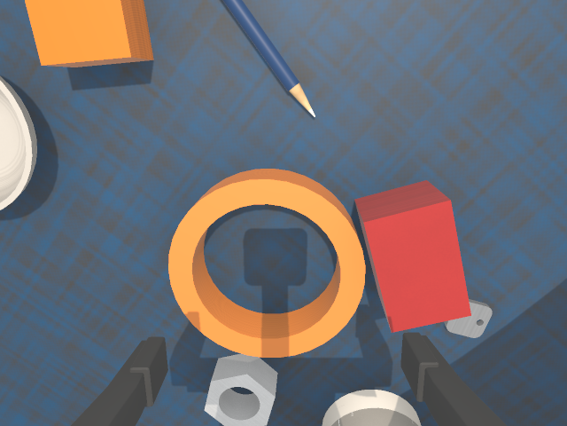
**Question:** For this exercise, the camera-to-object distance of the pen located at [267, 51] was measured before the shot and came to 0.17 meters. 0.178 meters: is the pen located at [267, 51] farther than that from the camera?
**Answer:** No

